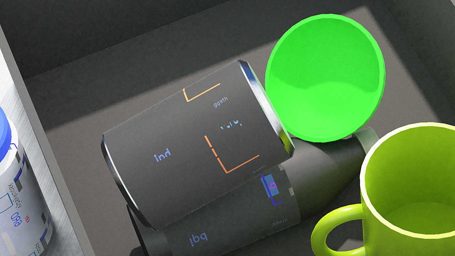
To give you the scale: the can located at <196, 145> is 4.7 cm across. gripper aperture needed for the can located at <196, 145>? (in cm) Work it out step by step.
Actual size = 4.7 cm (from the question)
There's nothing to calculate: the width is 4.7 cm.
